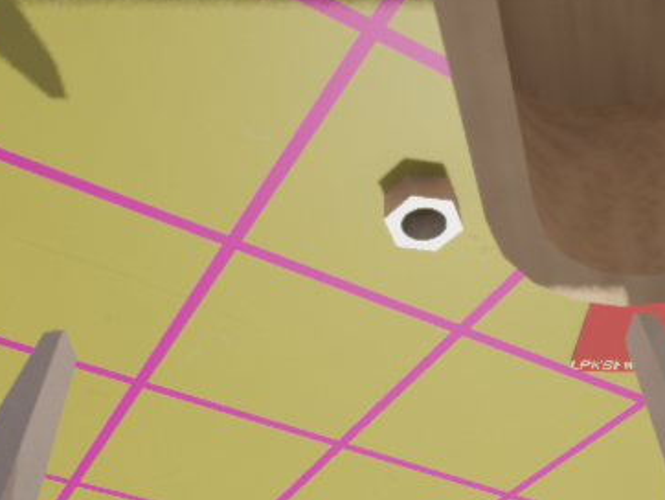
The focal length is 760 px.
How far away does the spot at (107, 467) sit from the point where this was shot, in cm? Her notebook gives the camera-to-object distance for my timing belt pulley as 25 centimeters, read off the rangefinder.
22 centimeters.
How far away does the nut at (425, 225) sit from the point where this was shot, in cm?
15 centimeters.
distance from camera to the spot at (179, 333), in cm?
18 centimeters.
